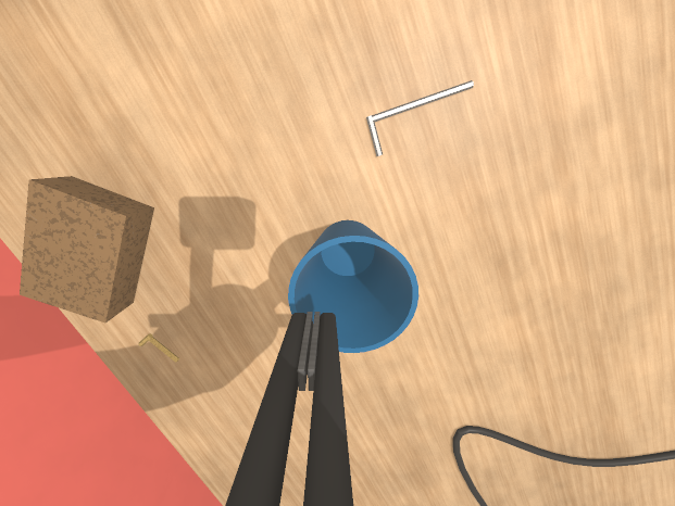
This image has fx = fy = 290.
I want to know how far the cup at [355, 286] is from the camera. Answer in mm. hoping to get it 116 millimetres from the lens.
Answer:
209 millimetres.
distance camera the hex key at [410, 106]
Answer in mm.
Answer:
187 millimetres.
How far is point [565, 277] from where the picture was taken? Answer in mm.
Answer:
229 millimetres.
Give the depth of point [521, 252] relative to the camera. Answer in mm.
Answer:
223 millimetres.
